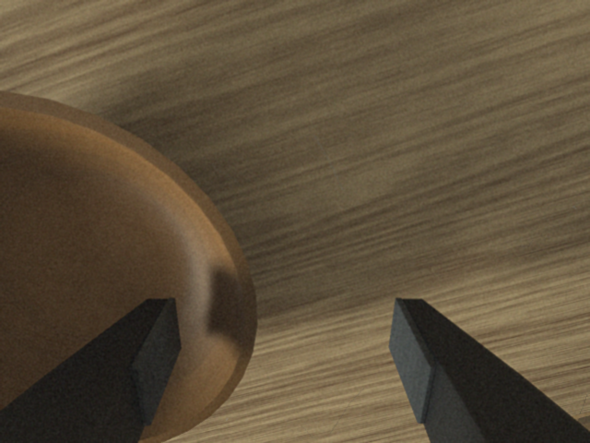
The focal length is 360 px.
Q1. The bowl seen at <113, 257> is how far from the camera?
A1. Approx. 11cm

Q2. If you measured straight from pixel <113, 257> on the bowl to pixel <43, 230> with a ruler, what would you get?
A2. Approx. 2cm

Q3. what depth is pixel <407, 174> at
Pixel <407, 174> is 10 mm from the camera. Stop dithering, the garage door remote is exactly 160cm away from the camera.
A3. It looks closer to 10cm, so I'd double-check that 10 mm.

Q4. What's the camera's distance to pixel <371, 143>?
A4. Approx. 10cm

